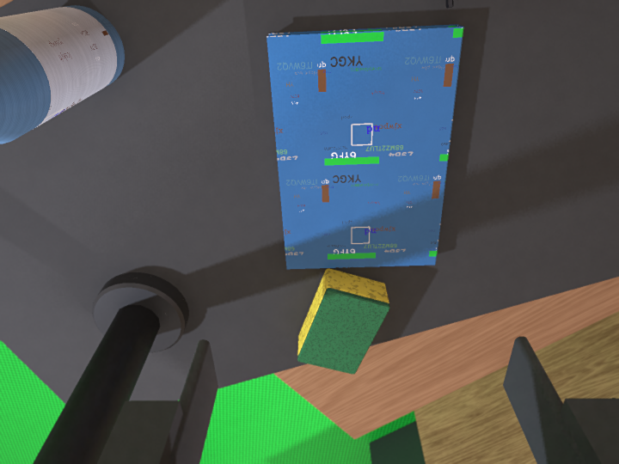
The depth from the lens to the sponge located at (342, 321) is 16.4 inches.
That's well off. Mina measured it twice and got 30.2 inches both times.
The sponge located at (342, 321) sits 30.2 inches from the camera.
